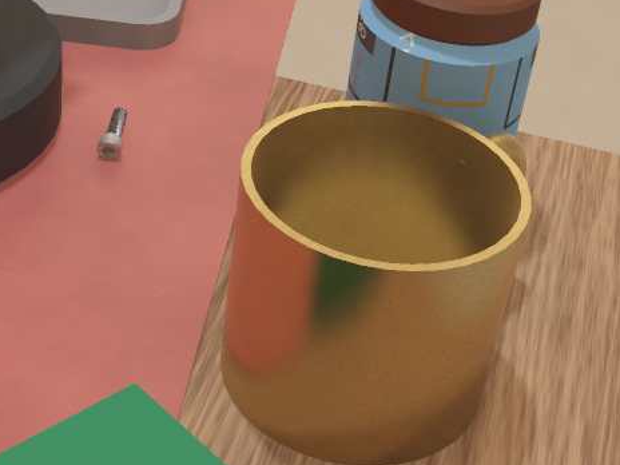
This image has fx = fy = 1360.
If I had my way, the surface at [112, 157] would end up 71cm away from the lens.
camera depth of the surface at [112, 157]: 52.2cm
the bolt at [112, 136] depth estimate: 52.1cm
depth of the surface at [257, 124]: 55.6cm
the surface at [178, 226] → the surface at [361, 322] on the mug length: 13.5cm
